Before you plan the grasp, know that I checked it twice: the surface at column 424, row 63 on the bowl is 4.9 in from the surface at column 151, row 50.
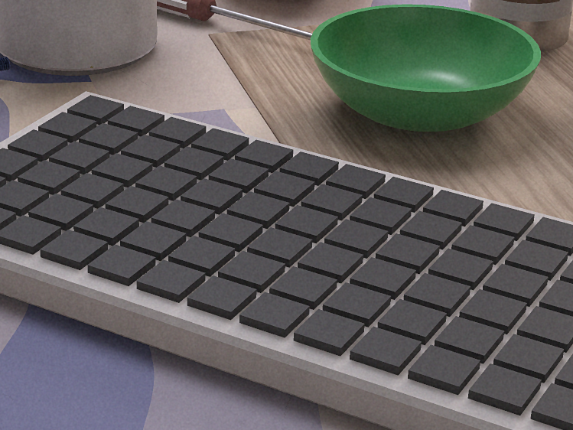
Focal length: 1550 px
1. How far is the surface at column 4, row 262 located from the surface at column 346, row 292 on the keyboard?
Straight line: 4.5 in.
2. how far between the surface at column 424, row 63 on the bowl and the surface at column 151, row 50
Straight line: 4.9 in.
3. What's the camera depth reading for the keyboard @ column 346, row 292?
19.4 in.
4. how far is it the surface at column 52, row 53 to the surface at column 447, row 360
It comes to 11.1 in.
